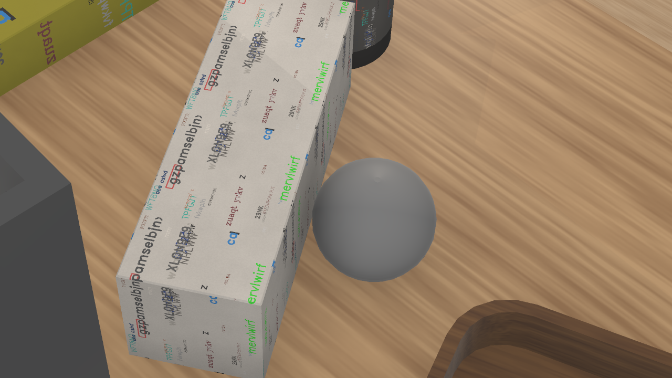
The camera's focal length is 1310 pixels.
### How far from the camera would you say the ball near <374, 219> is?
26.3 in

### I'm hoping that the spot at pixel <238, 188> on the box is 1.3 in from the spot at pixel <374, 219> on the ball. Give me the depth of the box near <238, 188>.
26.1 in

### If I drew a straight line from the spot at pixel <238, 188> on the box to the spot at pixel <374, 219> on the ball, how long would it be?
2.8 in

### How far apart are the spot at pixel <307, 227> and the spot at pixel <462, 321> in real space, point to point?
4.6 in

